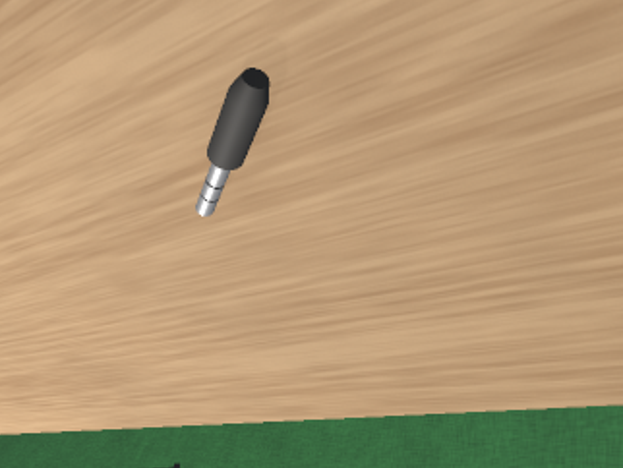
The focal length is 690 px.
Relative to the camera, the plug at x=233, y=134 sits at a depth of 19 cm.
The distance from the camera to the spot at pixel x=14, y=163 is 25 cm.
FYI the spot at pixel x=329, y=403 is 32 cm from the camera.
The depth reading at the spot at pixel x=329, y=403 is 32 cm.
